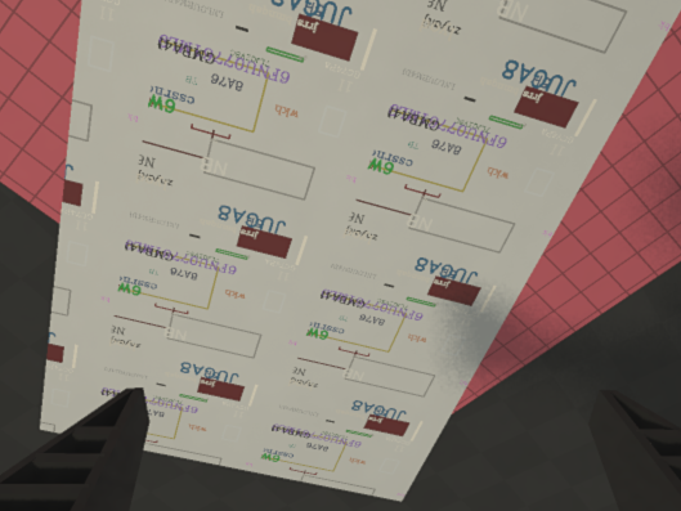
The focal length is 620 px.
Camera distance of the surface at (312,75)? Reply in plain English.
The depth of the surface at (312,75) is 23.8 centimetres.
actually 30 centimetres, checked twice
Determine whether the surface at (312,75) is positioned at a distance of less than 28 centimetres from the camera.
No.
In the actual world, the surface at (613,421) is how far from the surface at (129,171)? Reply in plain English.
The segment joining the surface at (613,421) and the surface at (129,171) has a length of 26.1 centimetres.
